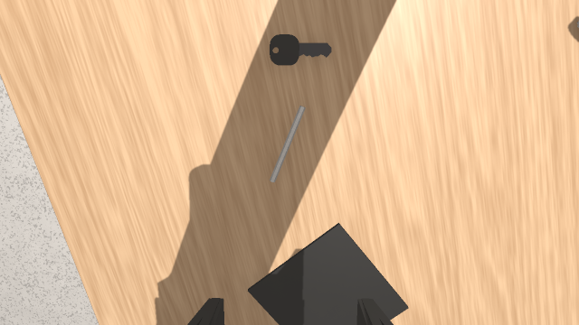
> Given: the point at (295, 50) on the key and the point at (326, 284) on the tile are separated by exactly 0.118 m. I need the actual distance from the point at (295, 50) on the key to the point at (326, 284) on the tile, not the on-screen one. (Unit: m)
Straight line: 0.118 m.
